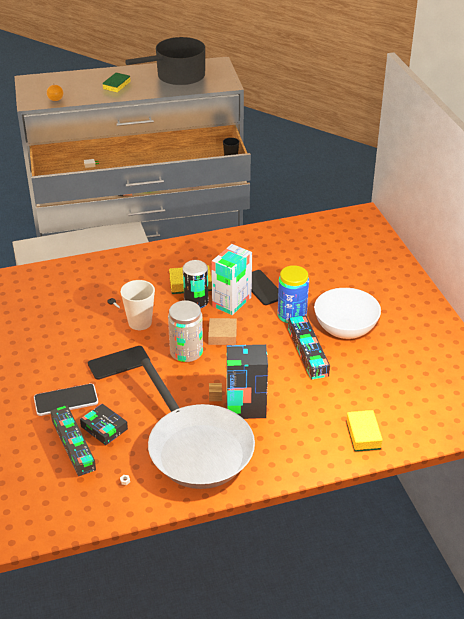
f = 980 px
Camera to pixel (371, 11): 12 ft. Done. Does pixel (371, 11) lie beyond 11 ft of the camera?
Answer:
Yes.
